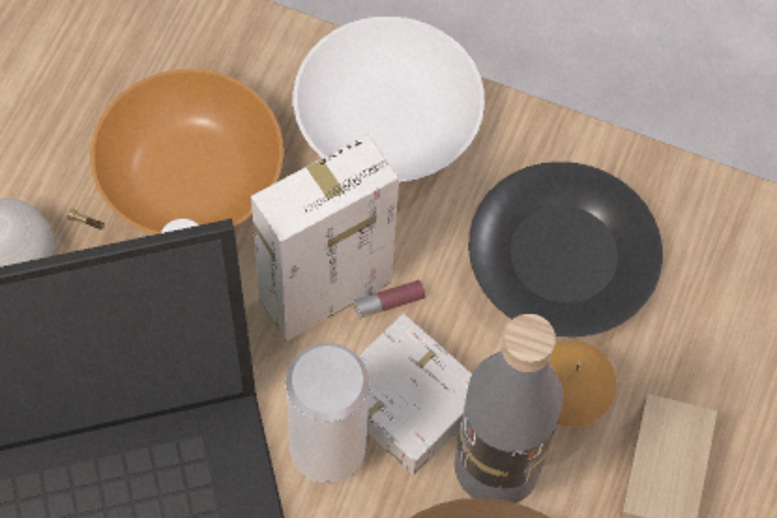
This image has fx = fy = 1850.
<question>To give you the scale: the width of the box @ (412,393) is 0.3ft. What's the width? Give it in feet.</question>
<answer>0.3</answer>
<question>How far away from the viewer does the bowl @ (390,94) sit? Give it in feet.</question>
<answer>5</answer>
